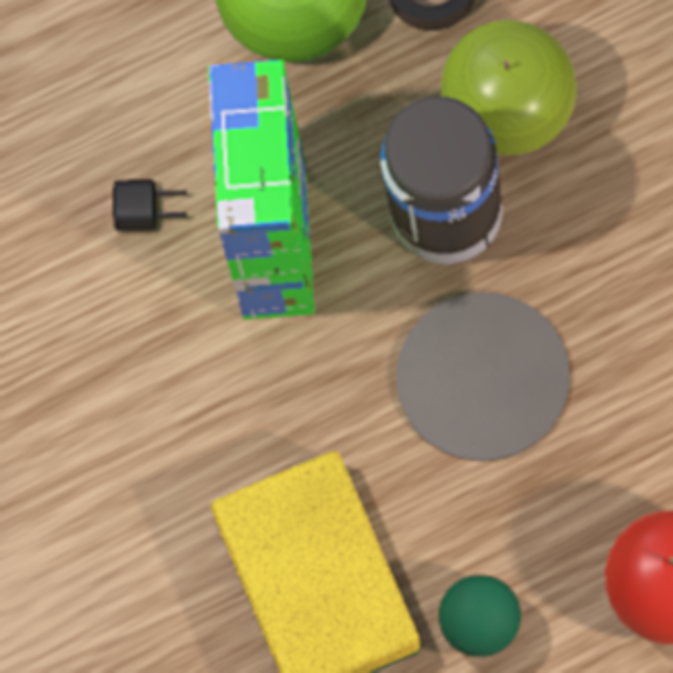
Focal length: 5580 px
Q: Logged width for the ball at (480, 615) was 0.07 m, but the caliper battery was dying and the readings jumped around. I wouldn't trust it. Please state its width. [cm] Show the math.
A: Distance ≈ 294.8 cm
Opposite edges: (439, 615), (520, 615)
Apparent size = 520 - 439 = 81 px
True size = distance · apparent size / focal length = 294.8 · 81 / 5580 = 4.3 cm
